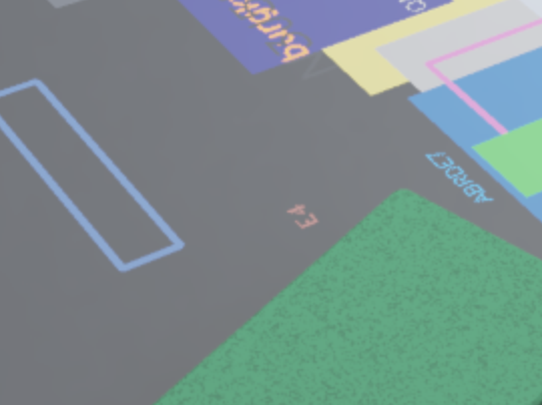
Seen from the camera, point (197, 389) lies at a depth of 36.5 cm.
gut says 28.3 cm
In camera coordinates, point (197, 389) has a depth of 36.5 cm.
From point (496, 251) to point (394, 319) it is 3.3 cm.
